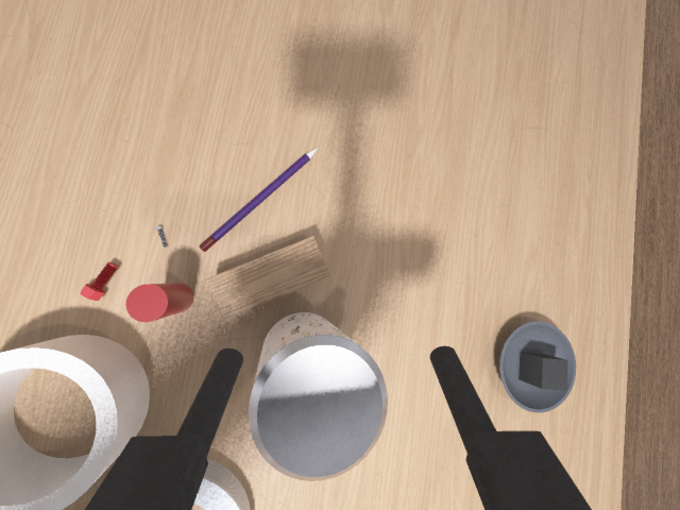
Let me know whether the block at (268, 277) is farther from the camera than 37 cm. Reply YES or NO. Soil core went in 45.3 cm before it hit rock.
NO
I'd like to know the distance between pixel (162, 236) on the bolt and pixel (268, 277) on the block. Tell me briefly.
The distance is about 9.3 cm.
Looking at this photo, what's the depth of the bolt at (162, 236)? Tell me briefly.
24.3 cm from the camera.
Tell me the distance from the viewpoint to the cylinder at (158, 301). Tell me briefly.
I'd estimate 18.8 cm.
